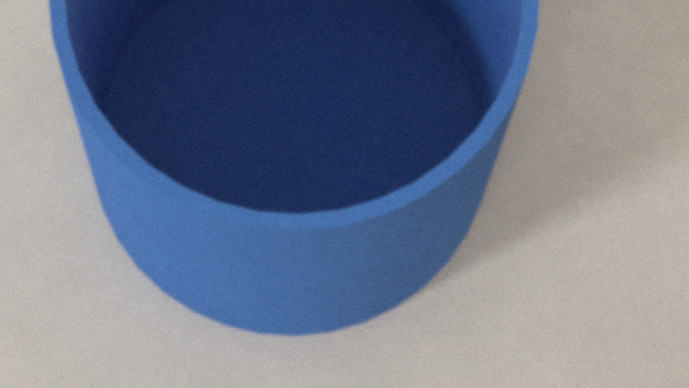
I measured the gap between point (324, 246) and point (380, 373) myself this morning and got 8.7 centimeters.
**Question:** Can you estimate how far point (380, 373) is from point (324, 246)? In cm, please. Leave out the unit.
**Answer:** 8.7

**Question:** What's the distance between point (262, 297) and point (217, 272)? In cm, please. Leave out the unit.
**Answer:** 1.7

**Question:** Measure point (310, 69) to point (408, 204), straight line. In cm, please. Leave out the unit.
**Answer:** 11.1

